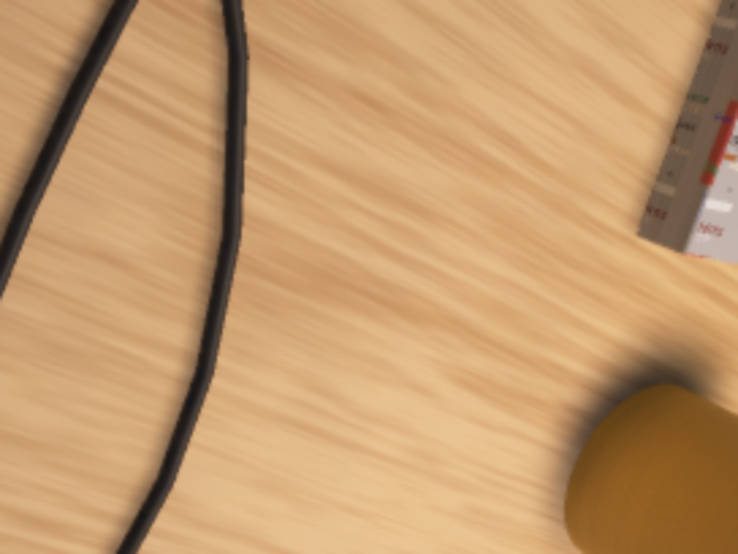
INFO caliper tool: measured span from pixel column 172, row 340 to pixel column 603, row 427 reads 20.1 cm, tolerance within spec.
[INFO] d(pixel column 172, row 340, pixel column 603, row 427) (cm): 20.1
